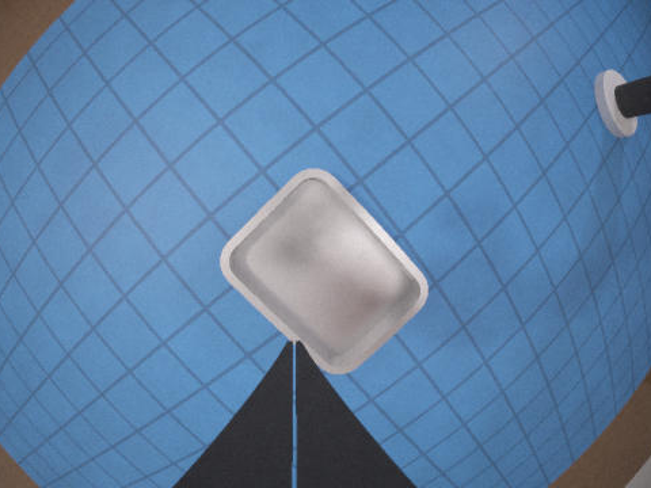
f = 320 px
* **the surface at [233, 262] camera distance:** 25.3 centimeters
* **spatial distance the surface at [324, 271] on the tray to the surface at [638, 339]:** 54.5 centimeters
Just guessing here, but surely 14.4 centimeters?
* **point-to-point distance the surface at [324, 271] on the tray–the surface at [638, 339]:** 54.5 centimeters
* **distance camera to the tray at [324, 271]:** 26.5 centimeters
